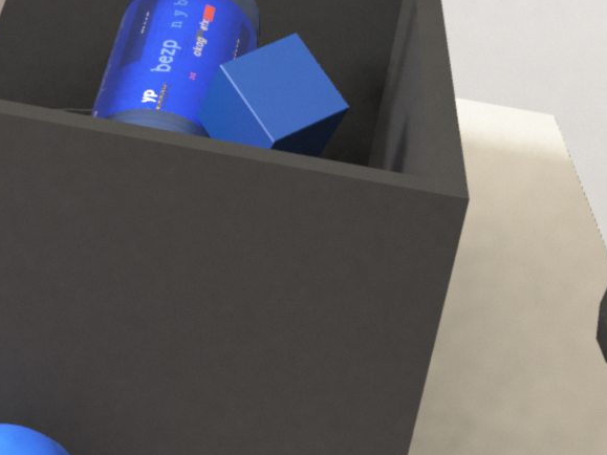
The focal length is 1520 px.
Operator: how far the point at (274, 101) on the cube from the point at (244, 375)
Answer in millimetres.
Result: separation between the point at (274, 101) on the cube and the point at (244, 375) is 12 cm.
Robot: 120 mm.
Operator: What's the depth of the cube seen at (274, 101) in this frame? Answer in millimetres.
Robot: 584 mm.
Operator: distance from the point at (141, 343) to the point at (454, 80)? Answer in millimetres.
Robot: 2708 mm.
